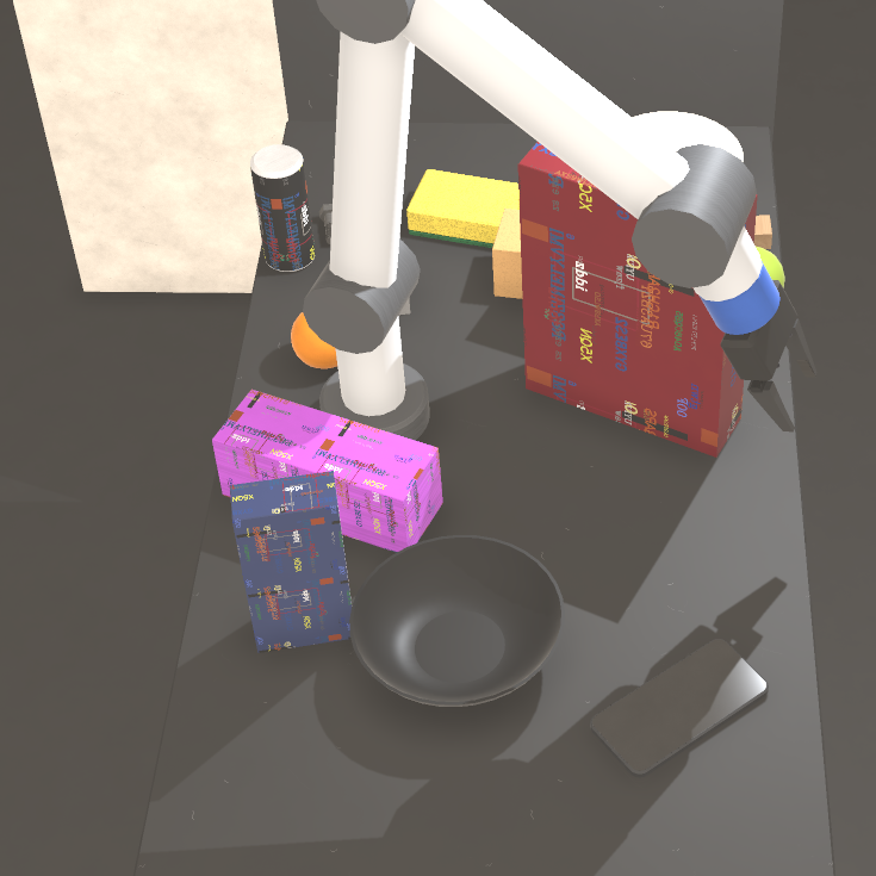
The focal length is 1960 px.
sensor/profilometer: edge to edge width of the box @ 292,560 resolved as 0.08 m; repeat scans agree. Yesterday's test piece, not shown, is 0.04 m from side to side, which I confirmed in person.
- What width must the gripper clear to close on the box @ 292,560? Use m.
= 0.08
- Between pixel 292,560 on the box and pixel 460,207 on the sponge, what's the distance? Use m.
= 0.54
